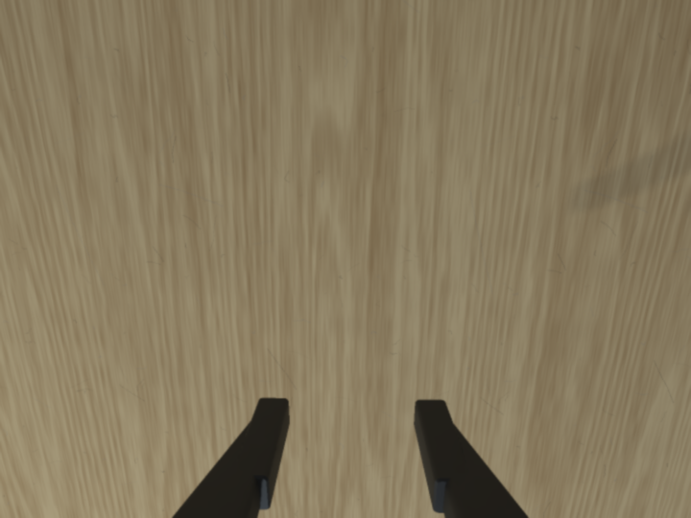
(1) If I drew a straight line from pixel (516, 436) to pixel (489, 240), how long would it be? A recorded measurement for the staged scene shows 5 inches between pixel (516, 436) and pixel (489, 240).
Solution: 5 inches
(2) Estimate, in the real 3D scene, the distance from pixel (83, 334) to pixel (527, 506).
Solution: Approximately 11.9 inches
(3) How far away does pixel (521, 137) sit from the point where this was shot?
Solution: Approximately 7.3 inches
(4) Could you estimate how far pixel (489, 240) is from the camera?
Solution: Approximately 7.9 inches
